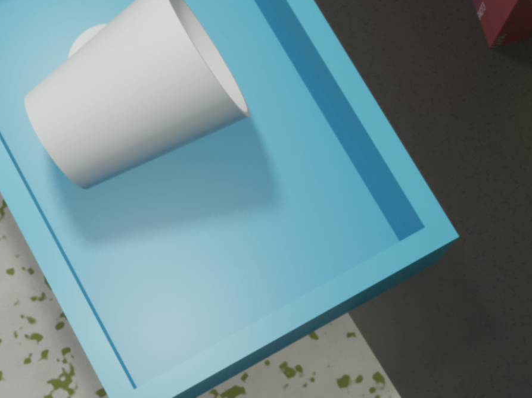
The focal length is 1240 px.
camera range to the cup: 25.5 in
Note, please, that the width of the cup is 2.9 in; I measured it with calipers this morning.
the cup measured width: 2.9 in
